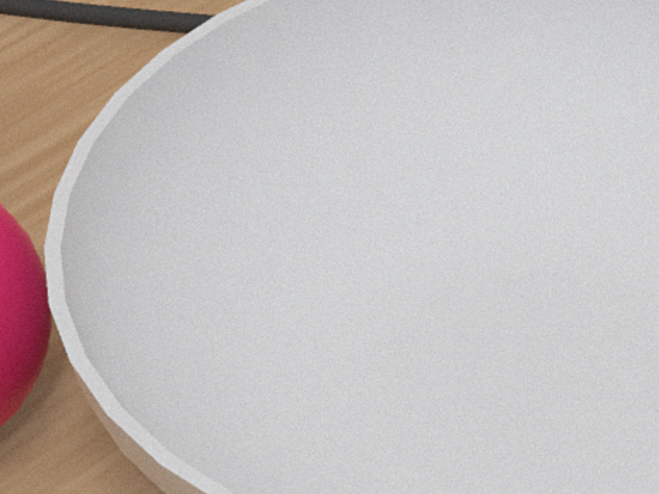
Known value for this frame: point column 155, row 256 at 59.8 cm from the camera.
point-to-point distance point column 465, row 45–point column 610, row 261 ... 5.6 cm.
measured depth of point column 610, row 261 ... 62.1 cm.
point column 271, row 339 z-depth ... 60.3 cm.
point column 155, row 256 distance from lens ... 59.8 cm.
